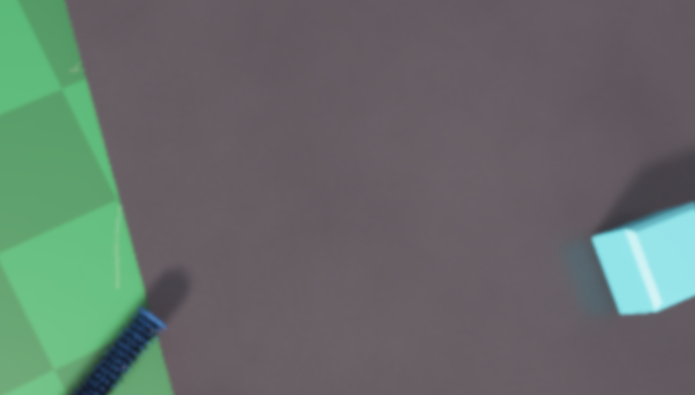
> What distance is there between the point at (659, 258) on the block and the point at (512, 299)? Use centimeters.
3.7
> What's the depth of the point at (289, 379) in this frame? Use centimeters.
24.5
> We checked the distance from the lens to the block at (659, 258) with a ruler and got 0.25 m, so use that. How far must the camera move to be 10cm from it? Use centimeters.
15
